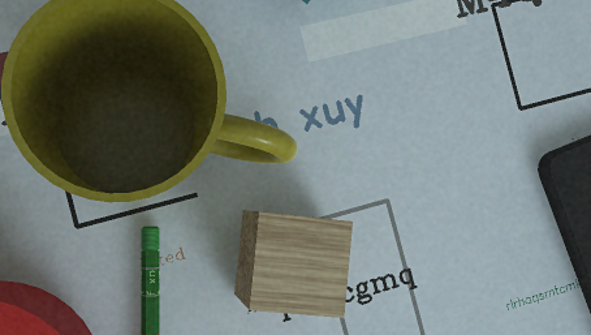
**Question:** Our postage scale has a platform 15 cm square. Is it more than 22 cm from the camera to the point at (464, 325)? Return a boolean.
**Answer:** true

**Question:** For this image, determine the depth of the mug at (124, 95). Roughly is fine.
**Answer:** I'd estimate 27 cm.

